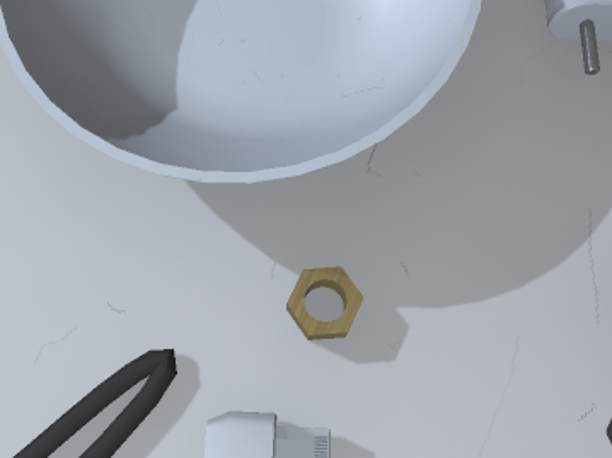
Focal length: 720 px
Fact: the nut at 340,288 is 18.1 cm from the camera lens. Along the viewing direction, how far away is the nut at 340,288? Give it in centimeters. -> 18.1
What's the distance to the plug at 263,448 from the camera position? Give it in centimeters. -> 16.5
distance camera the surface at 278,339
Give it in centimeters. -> 18.3
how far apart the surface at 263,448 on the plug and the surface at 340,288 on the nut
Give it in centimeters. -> 4.3
